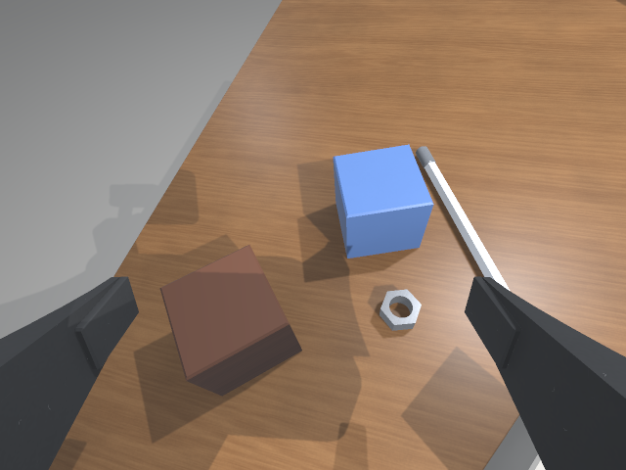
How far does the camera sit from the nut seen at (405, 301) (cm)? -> 15.5
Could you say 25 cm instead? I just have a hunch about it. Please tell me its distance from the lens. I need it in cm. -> 15.5
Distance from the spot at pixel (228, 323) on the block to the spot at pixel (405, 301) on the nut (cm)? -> 8.2
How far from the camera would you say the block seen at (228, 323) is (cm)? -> 12.1
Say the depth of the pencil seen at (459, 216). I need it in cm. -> 17.5
